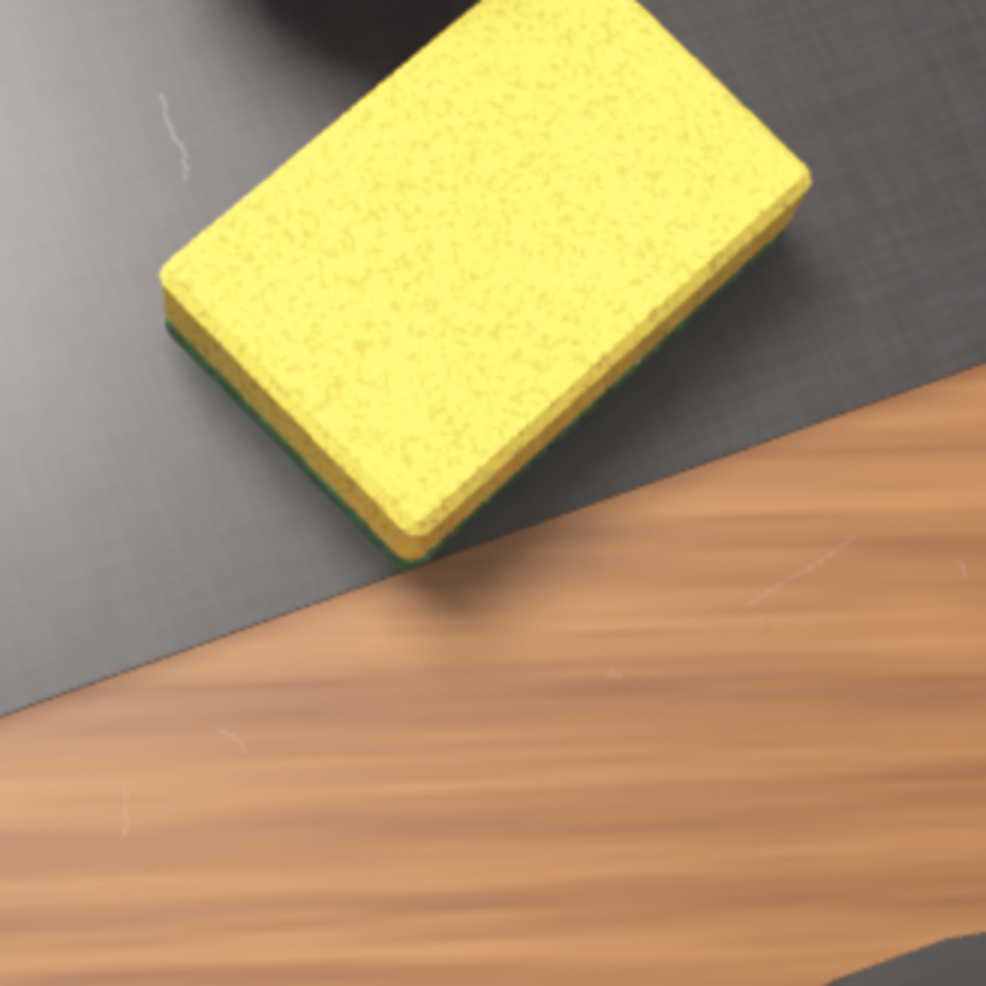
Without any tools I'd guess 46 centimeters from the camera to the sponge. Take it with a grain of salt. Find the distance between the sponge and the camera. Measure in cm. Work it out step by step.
Actual span ≈ 9.5 cm
Endpoints: (272, 434), (688, 55)
Span in pixels = √((688 - 272)² + (434 - 55)²) = 563 px
Focal length ≈ 2300 px
Depth = focal length · actual span / span in pixels = 2300 · 9.5 / 563 = 38.8 cm
